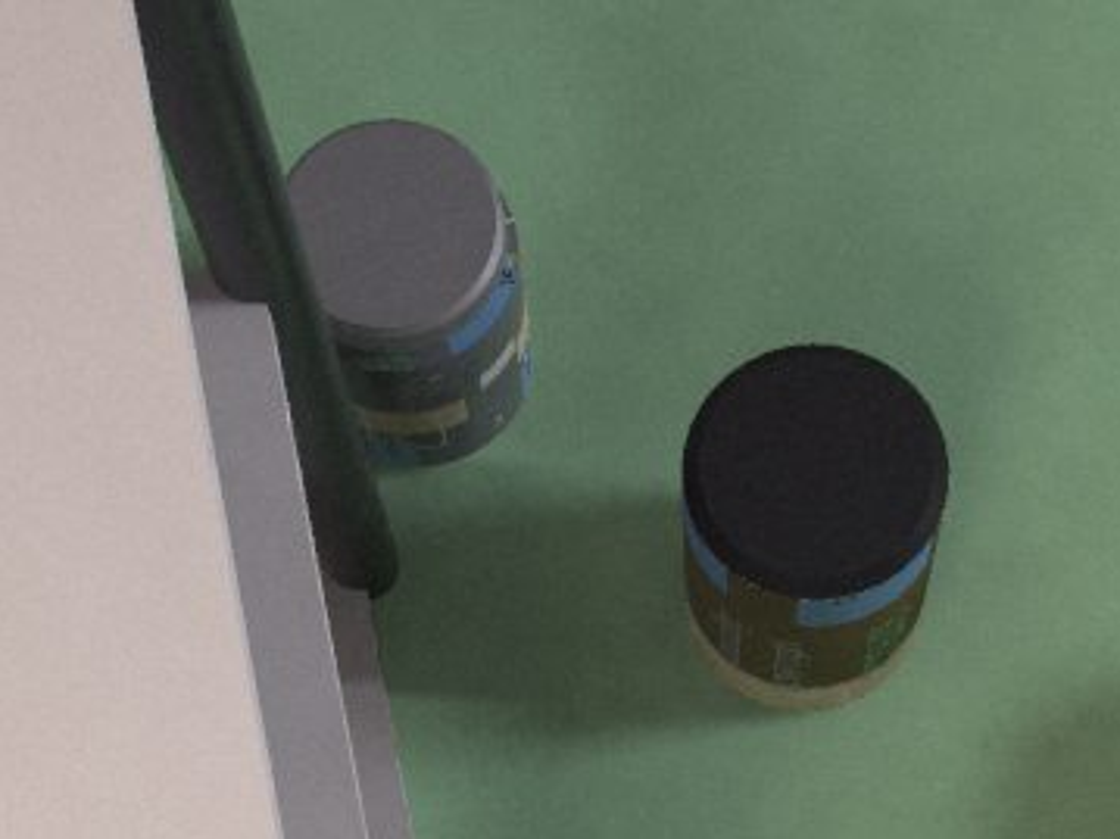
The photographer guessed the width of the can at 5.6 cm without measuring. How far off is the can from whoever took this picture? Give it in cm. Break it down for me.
True span ≈ 6.3 cm
Opposite edges: (684, 527), (940, 527)
Span in the image = 940 − 684 = 256 px
Focal length ≈ 3530 px
Depth = focal length × true span / span in the image = 3530 × 6.3 / 256 = 86.9 cm
